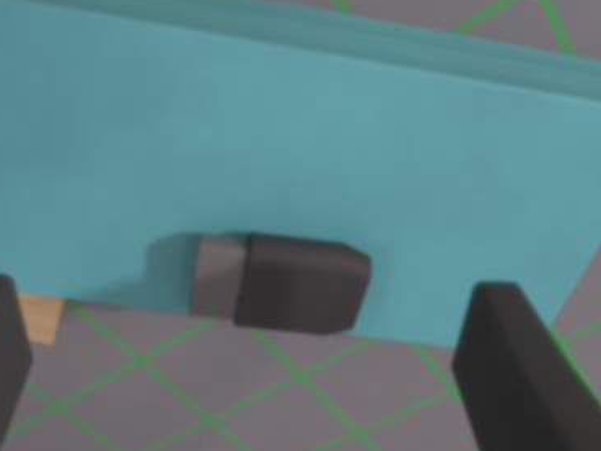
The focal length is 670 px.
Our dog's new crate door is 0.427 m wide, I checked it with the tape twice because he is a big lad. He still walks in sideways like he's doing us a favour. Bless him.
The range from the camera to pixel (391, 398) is 0.227 m.
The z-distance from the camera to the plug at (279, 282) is 0.143 m.
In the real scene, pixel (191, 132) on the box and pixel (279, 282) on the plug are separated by 0.037 m, point to point.
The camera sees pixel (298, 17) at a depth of 0.14 m.
